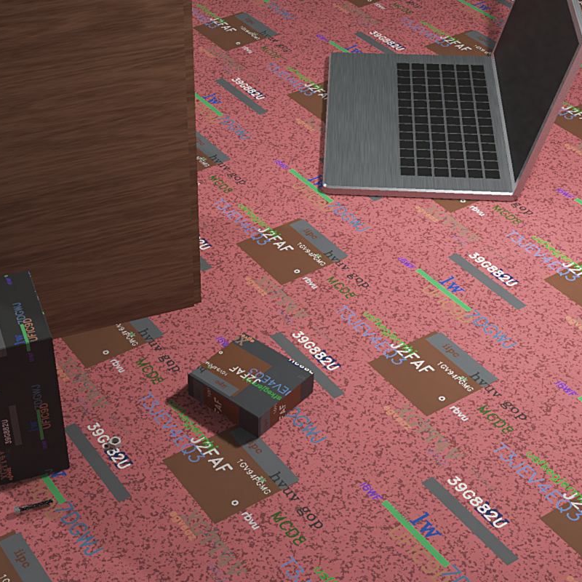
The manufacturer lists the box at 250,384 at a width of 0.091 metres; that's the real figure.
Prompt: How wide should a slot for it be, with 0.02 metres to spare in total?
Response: 0.111 metres

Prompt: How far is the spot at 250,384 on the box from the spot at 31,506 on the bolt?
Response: ~0.228 metres

